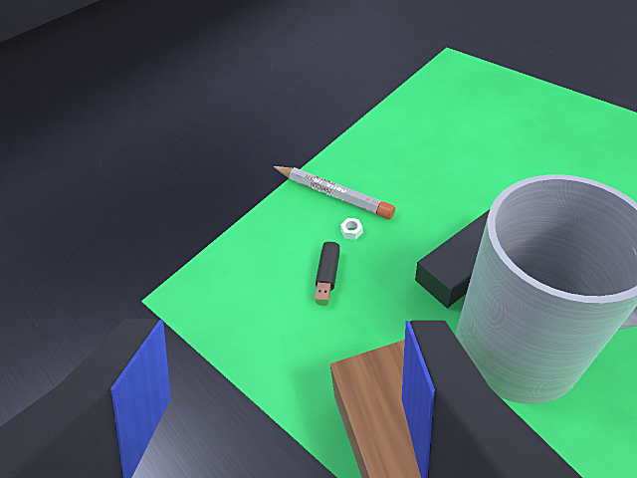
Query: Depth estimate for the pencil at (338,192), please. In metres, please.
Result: Measured from the camera, the pencil at (338,192) is 0.353 meters away.
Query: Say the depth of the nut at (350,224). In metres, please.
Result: The nut at (350,224) sits 0.341 meters from the camera.
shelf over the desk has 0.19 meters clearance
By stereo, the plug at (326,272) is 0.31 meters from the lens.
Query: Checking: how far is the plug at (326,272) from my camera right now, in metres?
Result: Along the camera's viewing axis, the plug at (326,272) is 0.31 meters out.
